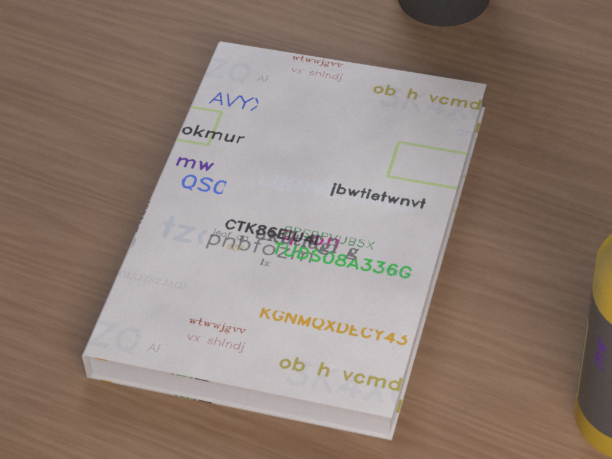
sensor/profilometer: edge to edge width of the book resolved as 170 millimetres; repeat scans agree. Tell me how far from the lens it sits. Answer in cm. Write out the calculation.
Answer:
Actual size = 17.0 cm (from the question)
Opposite edges: (153, 193), (438, 273)
Size in pixels = √((438 - 153)² + (273 - 193)²) = 296 px
Focal length ≈ 1680 px
Distance from the camera = focal length · actual size / size in pixels = 1680 · 17.0 / 296 = 96.5 cm
